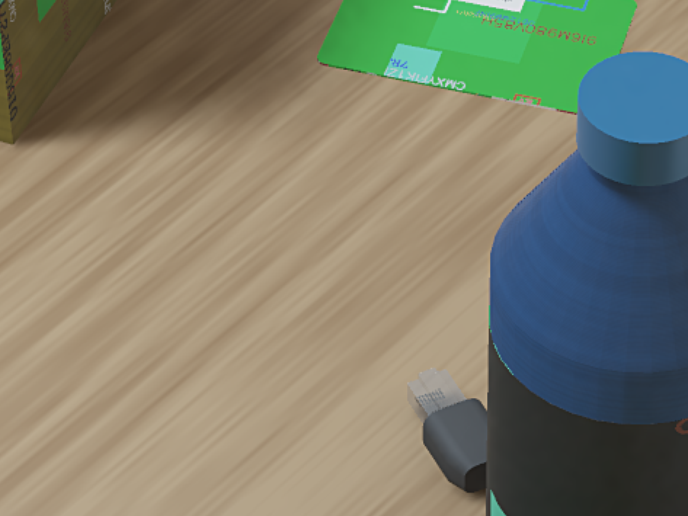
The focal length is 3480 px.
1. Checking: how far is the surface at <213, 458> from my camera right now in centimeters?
92.5 cm
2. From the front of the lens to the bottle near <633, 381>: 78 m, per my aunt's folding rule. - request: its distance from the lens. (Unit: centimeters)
78 m can't be right. It looks like about 78.1 cm.
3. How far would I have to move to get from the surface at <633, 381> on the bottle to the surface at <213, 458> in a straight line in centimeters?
17.7 cm
